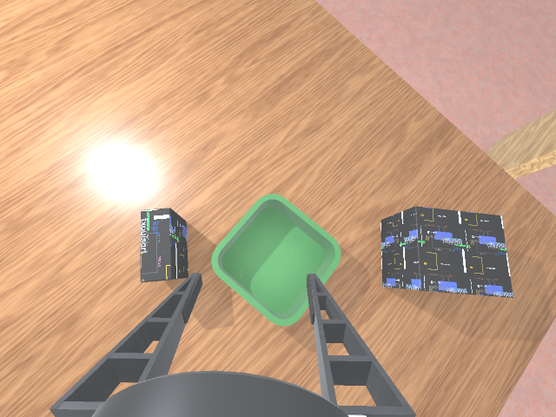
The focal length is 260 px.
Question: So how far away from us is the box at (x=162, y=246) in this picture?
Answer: 0.271m.

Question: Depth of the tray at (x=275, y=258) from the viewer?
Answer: 0.355m.

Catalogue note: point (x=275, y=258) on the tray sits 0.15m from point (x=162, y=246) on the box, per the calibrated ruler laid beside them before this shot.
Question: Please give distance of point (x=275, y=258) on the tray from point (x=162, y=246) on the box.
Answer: 0.15m.

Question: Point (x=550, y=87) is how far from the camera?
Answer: 1.784m.

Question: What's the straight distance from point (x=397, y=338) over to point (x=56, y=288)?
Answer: 0.451m.

